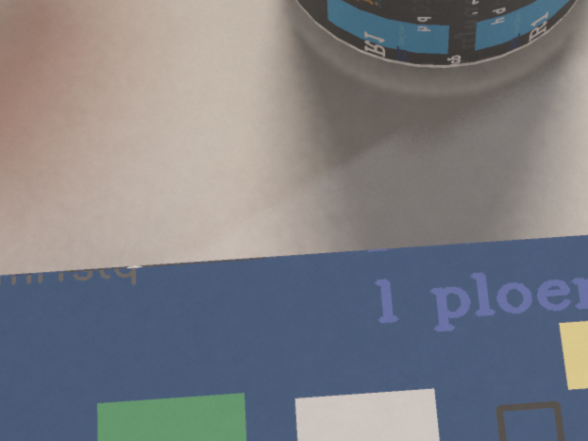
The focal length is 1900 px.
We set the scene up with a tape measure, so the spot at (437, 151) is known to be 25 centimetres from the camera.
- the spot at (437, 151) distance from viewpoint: 25 centimetres
